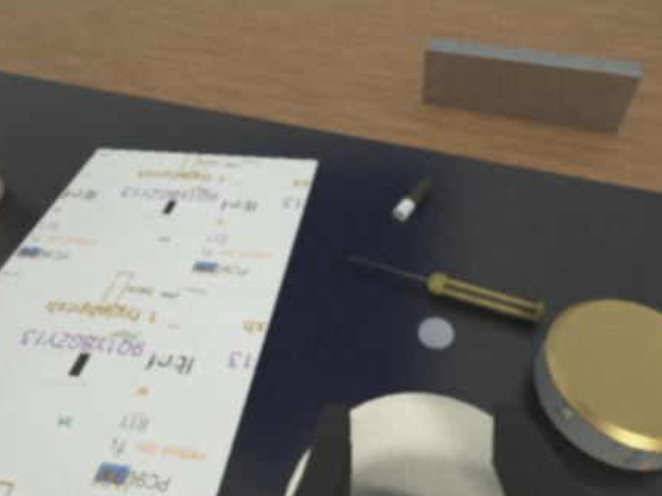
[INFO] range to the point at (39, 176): 44cm
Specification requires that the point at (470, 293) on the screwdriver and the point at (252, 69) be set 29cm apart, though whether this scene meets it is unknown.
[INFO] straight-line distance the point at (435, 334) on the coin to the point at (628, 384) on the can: 11cm
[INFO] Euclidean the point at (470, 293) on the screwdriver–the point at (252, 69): 236cm
